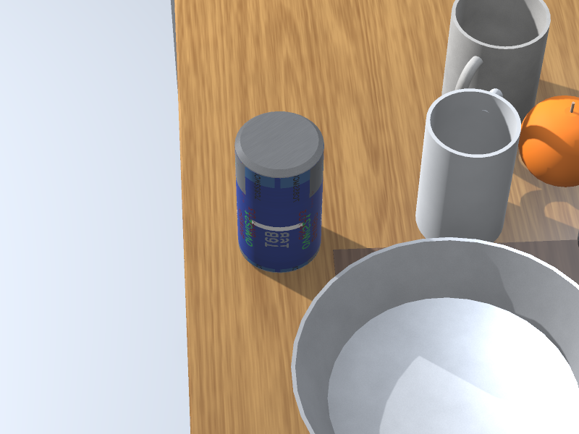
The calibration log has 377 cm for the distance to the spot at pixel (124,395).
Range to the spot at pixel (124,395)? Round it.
377 cm
